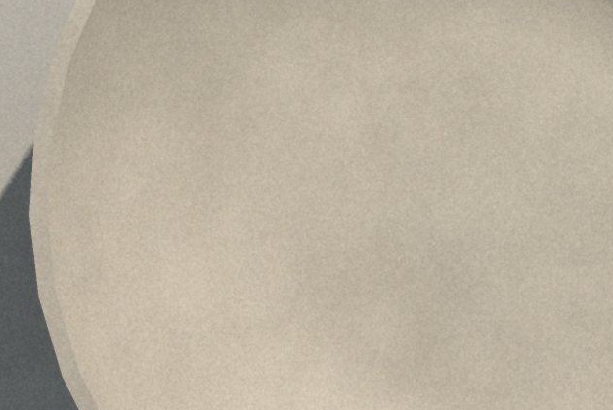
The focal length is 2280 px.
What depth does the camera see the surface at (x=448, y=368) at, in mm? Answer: 419 millimeters
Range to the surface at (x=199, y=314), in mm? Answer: 411 millimeters
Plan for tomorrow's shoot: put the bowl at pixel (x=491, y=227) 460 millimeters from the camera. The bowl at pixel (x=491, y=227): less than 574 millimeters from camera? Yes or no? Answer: Yes
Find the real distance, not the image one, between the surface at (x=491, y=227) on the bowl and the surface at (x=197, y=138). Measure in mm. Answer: 57 millimeters
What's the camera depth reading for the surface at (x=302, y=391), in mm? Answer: 416 millimeters
